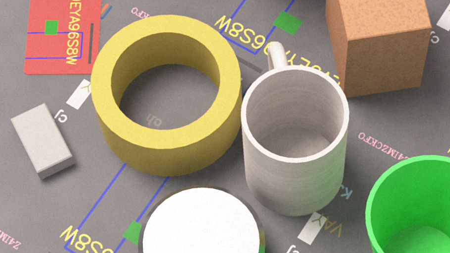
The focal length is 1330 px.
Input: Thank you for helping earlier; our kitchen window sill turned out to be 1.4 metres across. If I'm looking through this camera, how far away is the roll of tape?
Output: About 0.957 metres.
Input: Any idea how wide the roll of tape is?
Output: Somewhere near 0.102 metres.
